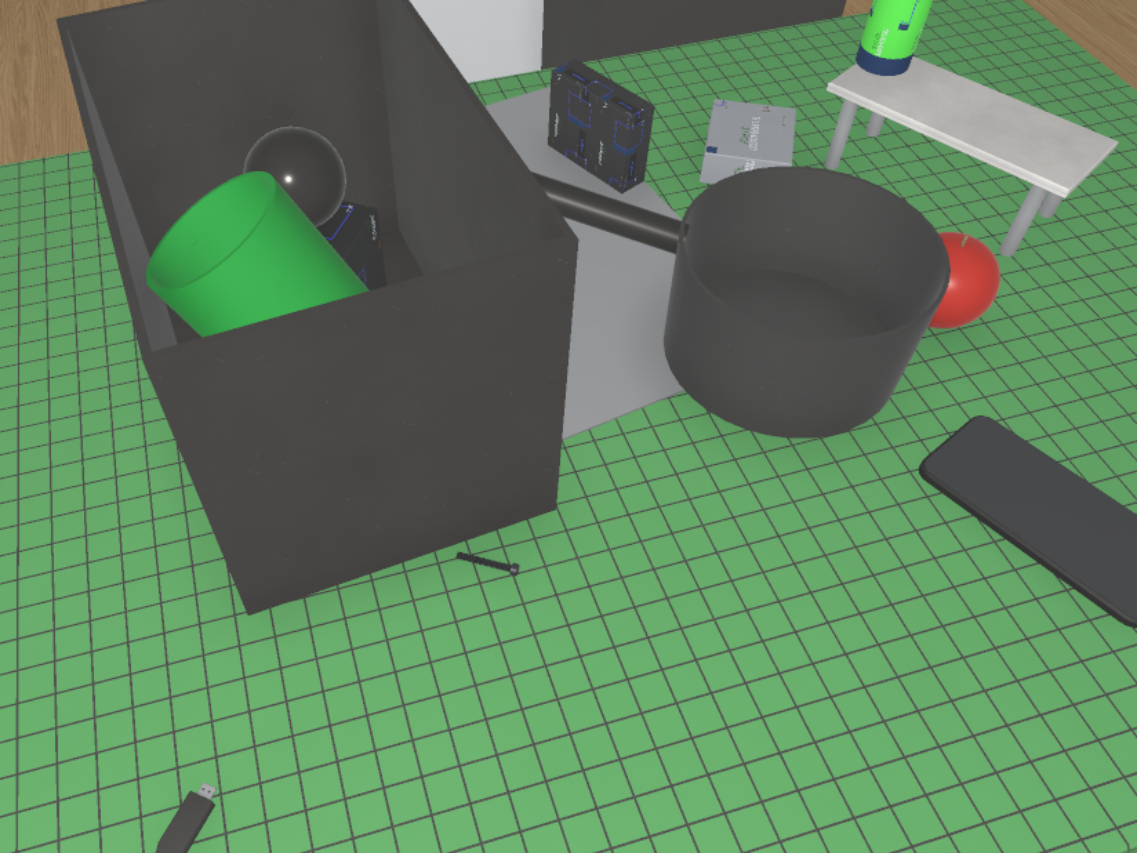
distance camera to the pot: 75 cm
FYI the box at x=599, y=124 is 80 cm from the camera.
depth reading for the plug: 50 cm
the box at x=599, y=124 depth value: 80 cm
